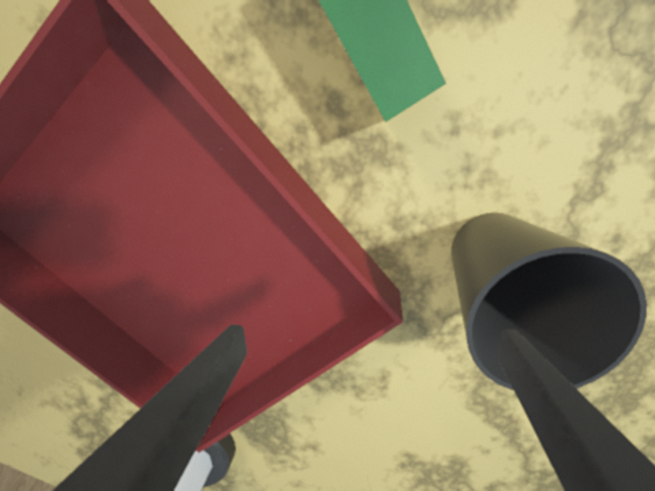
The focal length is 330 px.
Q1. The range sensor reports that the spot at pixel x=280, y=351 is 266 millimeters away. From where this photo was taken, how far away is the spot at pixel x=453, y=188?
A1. The camera is 203 millimeters from the spot at pixel x=453, y=188.

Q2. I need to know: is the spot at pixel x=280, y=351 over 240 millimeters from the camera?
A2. yes

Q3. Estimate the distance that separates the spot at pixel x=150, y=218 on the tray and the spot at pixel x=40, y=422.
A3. I get 245 millimeters.

